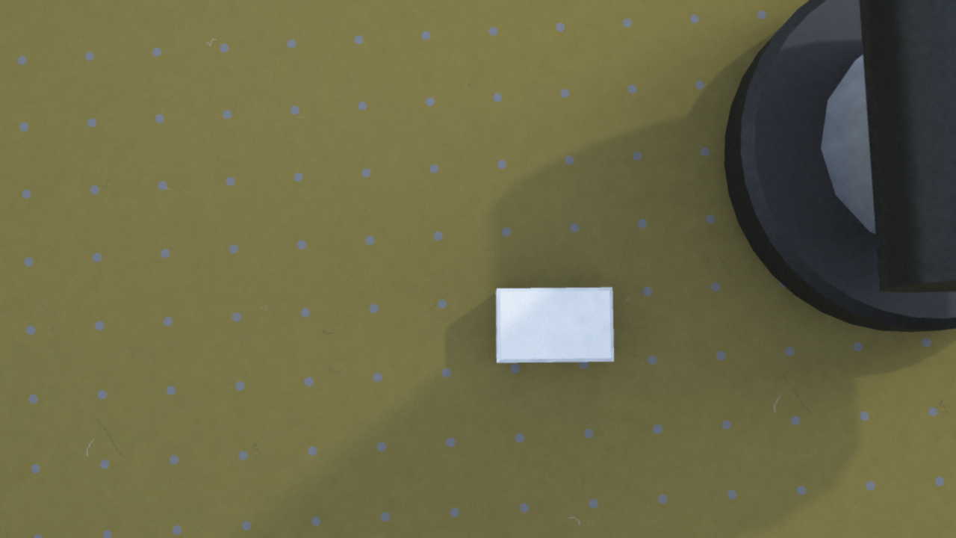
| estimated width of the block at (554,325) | 2.6 cm |
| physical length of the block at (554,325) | 4.1 cm |
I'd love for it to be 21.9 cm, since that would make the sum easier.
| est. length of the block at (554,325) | 4.1 cm |
